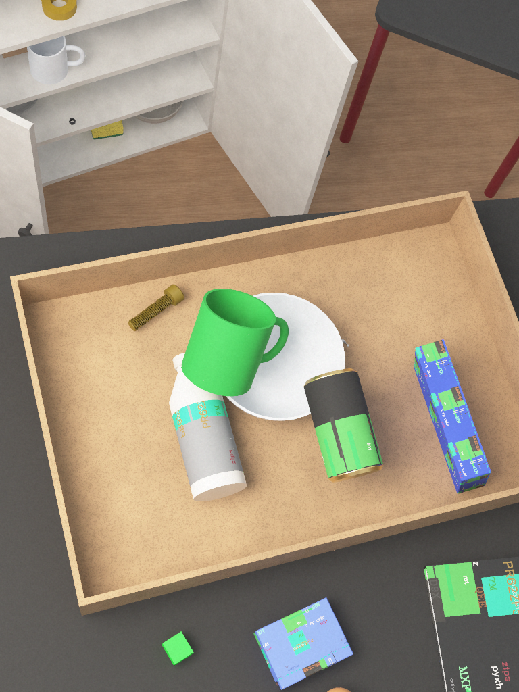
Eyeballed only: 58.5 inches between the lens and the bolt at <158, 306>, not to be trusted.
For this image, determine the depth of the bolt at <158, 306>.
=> 51.6 inches
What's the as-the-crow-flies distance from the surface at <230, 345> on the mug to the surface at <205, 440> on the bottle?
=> 4.9 inches
